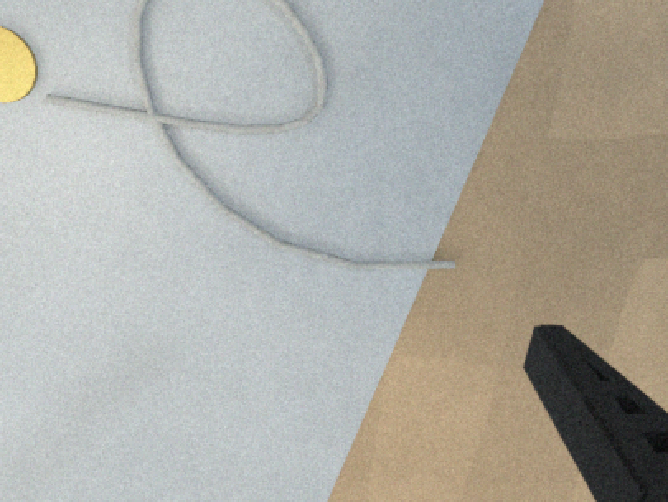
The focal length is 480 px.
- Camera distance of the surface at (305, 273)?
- Around 195 millimeters
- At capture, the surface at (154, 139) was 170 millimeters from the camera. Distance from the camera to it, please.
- 170 millimeters
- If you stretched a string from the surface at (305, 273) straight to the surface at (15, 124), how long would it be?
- Around 119 millimeters
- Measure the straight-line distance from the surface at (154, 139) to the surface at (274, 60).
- Around 52 millimeters
